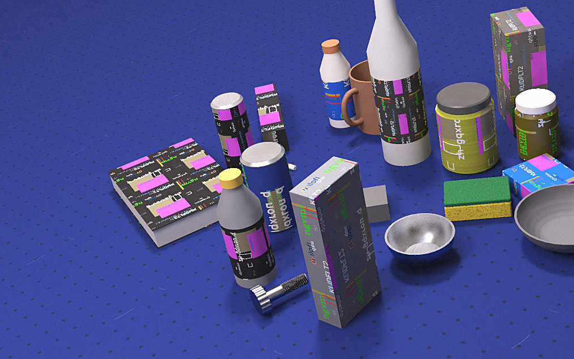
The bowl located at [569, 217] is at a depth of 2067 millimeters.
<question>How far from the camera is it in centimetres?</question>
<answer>In camera coordinates, the bowl located at [569, 217] has a depth of 206.7 cm.</answer>
